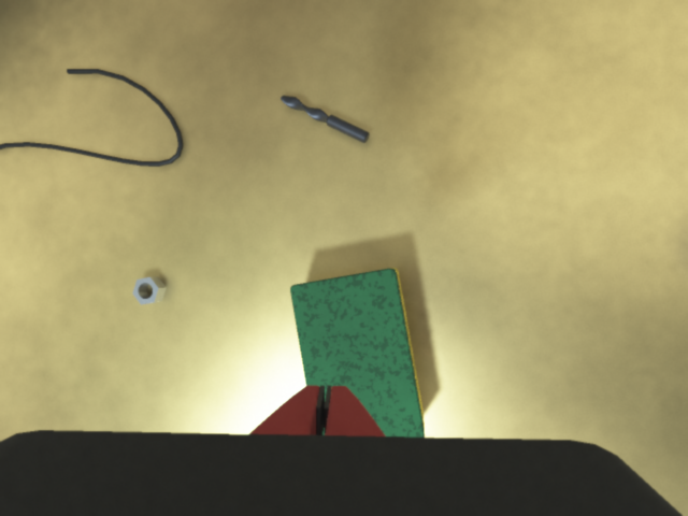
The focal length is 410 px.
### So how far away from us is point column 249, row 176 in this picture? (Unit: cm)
30.9

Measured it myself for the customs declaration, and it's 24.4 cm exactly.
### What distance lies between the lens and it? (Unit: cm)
24.4

